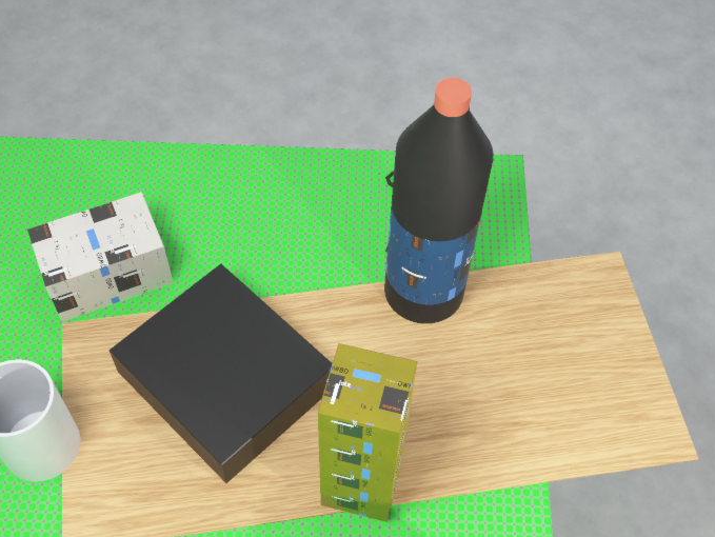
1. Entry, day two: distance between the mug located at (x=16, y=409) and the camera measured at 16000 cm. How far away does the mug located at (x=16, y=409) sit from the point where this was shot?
About 94.4 cm, going by the photo. Is 16000 cm a typo?
